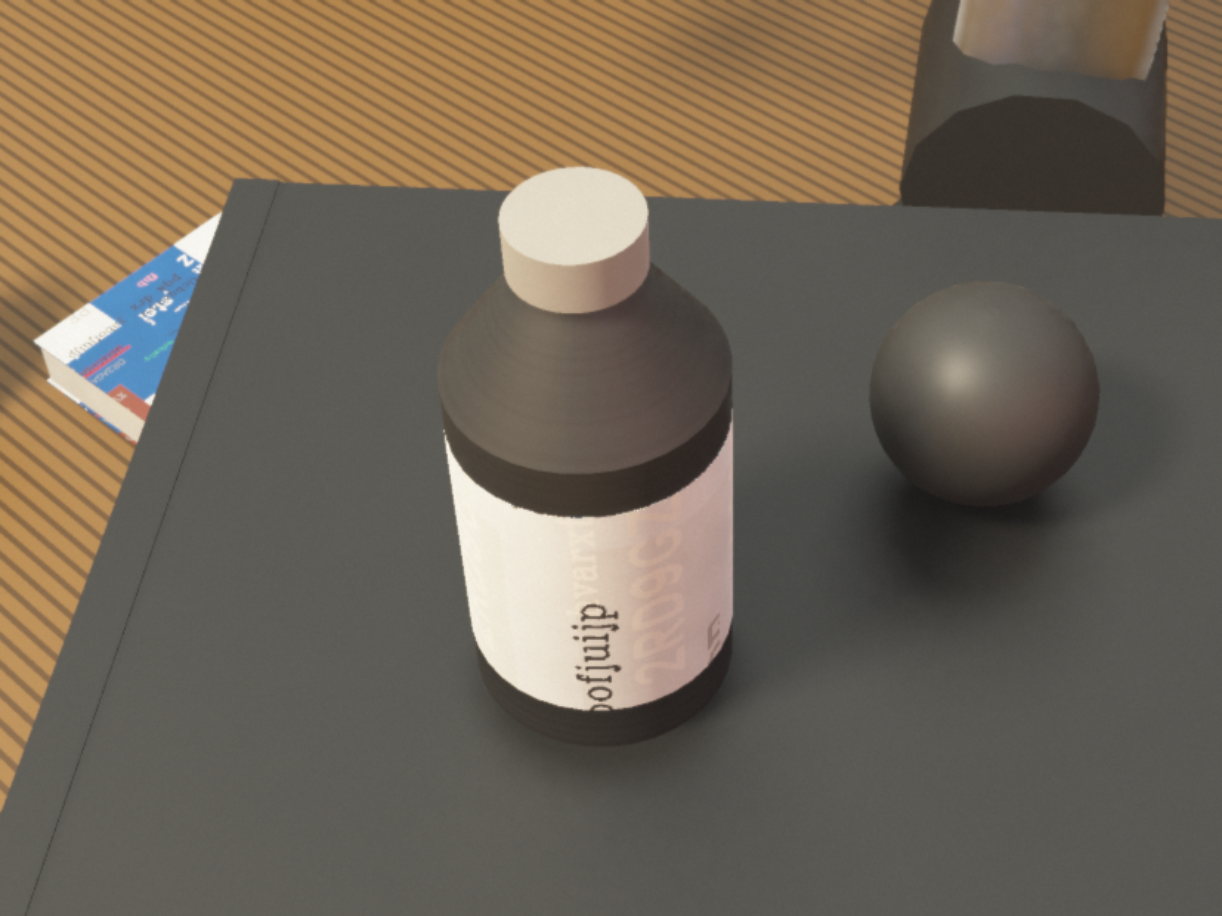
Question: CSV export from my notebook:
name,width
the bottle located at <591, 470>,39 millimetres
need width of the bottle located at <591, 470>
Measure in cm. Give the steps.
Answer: Real size ≈ 3.9 cm (given)
Answer: 3.9 cm
